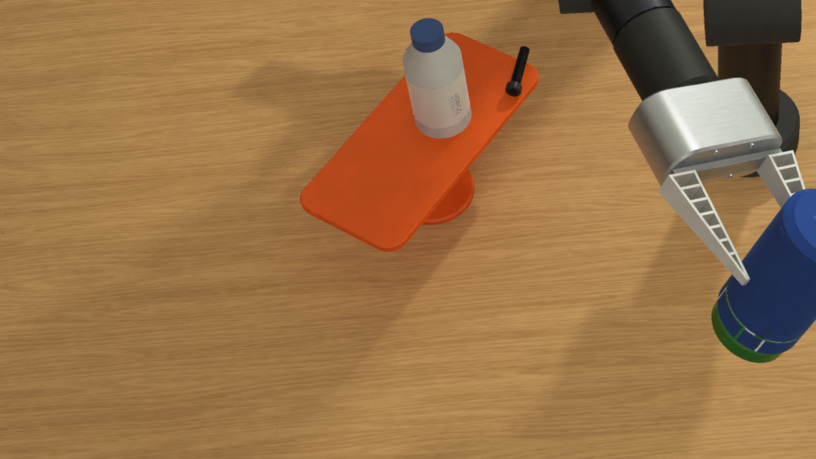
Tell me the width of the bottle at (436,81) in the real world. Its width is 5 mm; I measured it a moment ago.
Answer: I think there's been a mix-up: it looks like 5 cm, not 5 mm.
